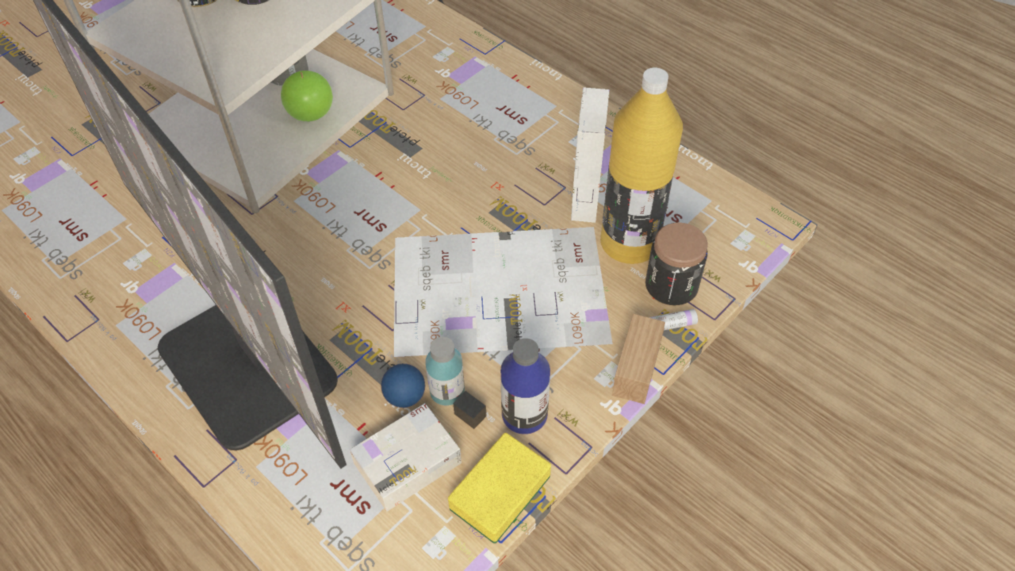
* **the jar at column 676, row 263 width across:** 72mm
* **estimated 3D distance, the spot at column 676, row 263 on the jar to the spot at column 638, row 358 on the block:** 140mm
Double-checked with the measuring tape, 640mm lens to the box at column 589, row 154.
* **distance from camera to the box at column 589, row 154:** 640mm
